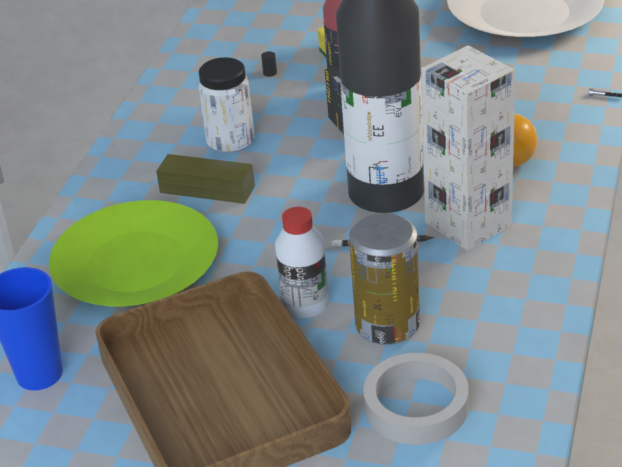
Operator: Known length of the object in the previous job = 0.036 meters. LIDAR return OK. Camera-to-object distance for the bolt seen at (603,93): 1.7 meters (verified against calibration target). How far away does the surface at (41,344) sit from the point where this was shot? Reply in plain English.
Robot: 1.32 meters from the camera.
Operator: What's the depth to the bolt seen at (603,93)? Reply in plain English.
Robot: The stated value is 1.7 meters.
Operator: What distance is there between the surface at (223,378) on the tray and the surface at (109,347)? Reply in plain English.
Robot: I get 0.13 meters.
